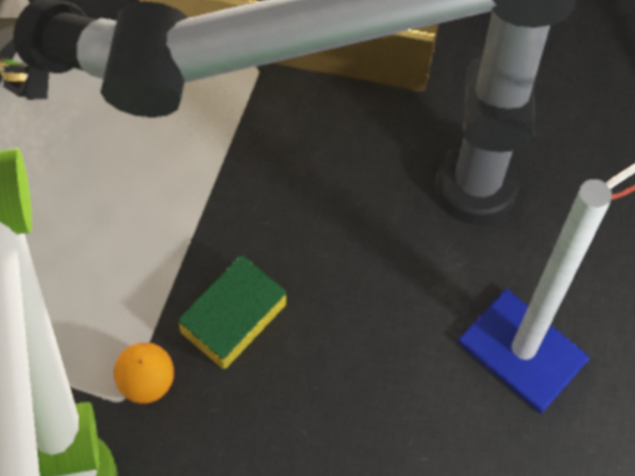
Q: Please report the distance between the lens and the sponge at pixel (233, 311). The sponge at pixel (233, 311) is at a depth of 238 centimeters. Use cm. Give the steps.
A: Distance from the camera = 238.0 cm, as given
So the depth is 238.0 cm.
